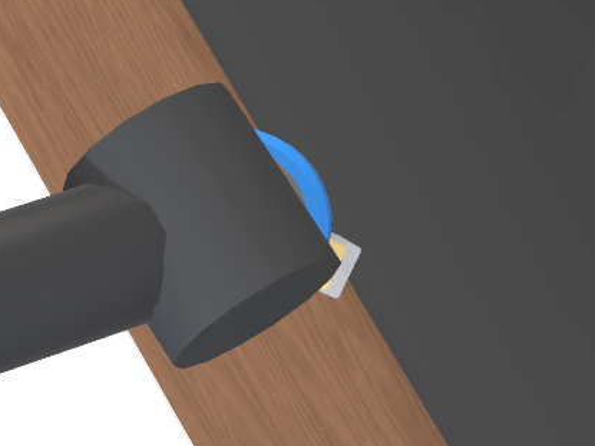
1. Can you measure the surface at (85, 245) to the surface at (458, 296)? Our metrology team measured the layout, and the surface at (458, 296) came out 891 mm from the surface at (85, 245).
891 mm.
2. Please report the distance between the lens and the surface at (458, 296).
1666 mm.
